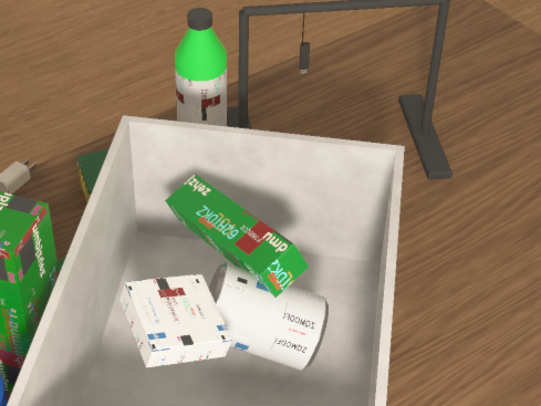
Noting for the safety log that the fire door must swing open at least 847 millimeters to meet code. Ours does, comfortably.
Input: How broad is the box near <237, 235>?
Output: about 49 millimeters
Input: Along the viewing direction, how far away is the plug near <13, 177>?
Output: about 1274 millimeters
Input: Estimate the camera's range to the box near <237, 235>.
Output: about 1015 millimeters
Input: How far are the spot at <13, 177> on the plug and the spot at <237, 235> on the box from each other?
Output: about 373 millimeters
